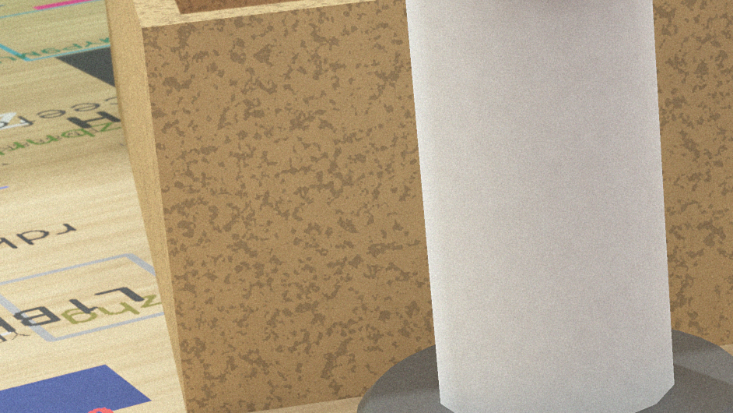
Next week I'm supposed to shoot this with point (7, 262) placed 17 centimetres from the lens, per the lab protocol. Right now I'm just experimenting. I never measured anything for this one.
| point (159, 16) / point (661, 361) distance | 19 centimetres |
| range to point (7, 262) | 88 centimetres |
